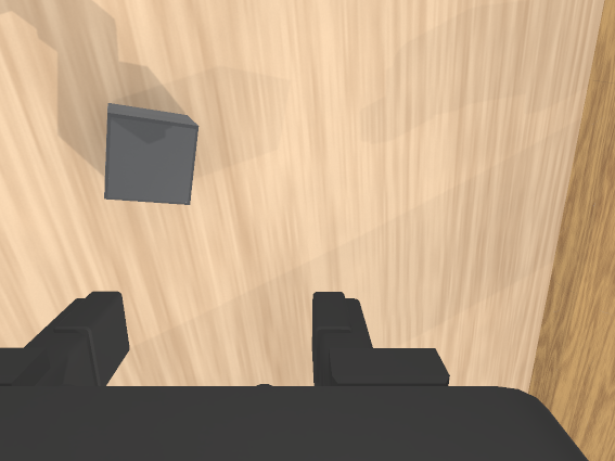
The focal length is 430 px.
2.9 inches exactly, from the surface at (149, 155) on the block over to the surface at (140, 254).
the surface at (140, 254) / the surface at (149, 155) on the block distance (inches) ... 2.9
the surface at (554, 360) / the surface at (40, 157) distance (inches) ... 33.4
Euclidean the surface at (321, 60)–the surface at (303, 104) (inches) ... 1
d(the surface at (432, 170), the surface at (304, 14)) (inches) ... 5.2
